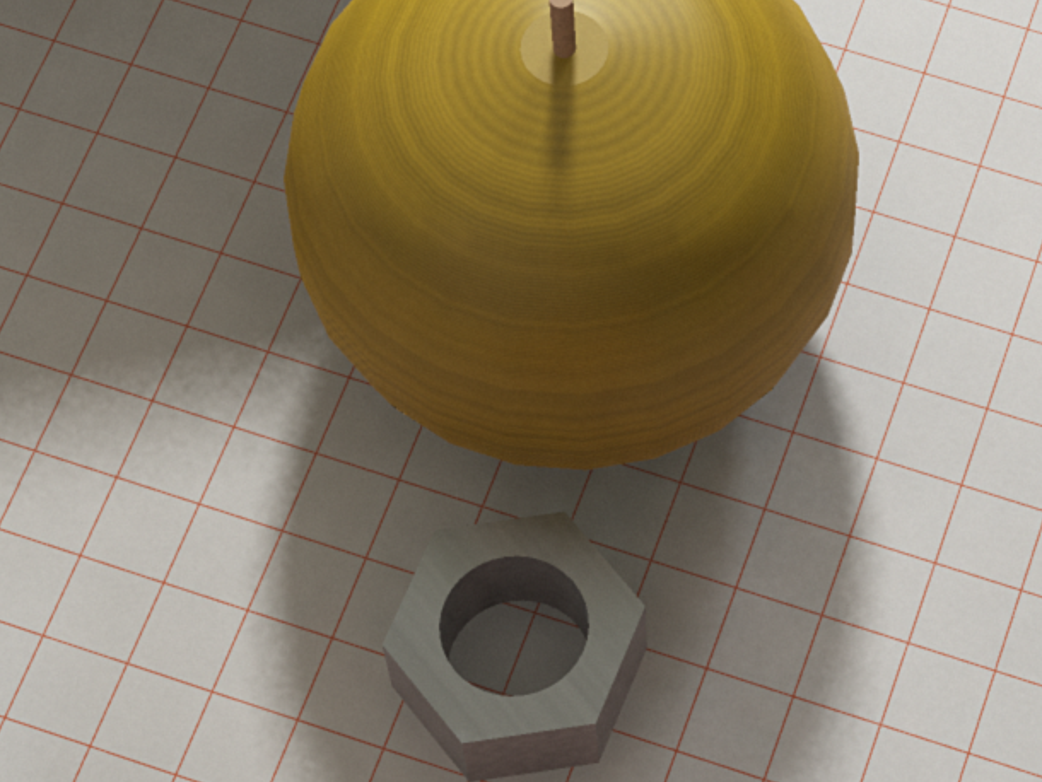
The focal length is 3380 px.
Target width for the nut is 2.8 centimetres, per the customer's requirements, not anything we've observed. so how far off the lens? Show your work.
Physical size ≈ 2.9 cm
Opposite edges: (389, 665), (644, 627)
Apparent size = sqrt((644 - 389)^2 + (665 - 627)^2) = 258 px
Depth = focal length * physical size / apparent size = 3380 * 2.9 / 258 = 38.0 cm
